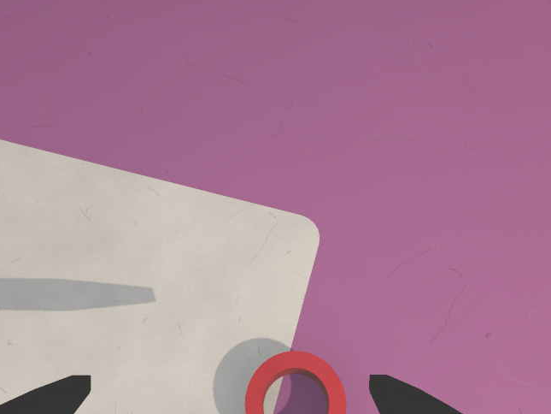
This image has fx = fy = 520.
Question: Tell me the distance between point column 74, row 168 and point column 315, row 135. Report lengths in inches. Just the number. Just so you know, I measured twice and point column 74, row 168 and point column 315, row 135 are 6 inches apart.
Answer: 6

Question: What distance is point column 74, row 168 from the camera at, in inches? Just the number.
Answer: 13

